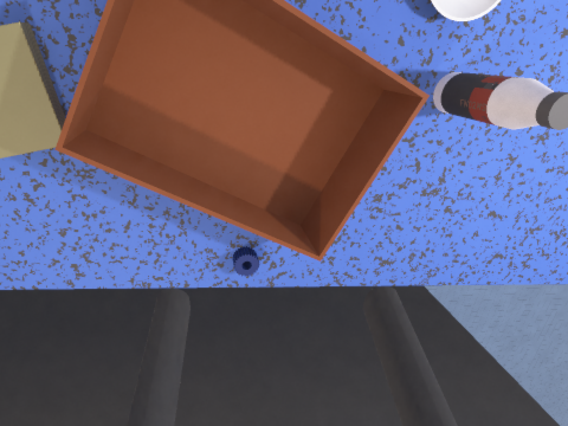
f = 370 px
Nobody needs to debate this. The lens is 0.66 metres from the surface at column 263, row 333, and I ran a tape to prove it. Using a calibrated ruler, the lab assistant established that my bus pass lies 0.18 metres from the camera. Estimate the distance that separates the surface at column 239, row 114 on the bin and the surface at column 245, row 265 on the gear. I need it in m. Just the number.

0.16

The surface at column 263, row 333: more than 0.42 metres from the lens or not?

Yes.

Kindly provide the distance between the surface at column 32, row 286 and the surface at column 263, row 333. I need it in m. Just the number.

0.4

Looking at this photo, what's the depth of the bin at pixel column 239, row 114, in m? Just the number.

0.33

